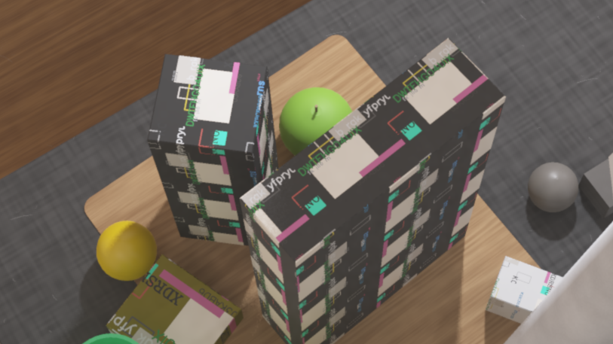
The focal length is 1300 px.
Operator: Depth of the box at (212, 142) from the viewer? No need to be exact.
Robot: 0.92 m
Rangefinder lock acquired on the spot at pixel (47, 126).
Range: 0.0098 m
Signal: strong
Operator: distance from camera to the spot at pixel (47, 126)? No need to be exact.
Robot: It looks closer to 1.46 m, so I'd double-check that 0.0098 m.
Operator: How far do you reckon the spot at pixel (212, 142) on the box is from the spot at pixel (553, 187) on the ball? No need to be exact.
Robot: 0.32 m
